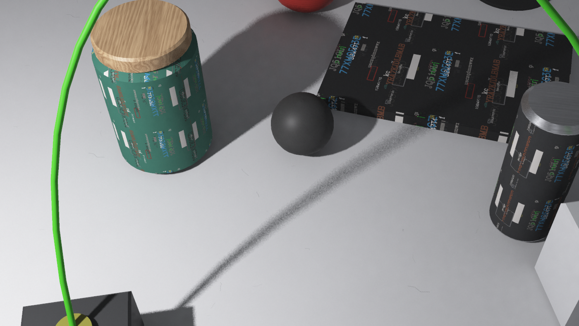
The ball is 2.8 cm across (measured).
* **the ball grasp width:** 2.8 cm
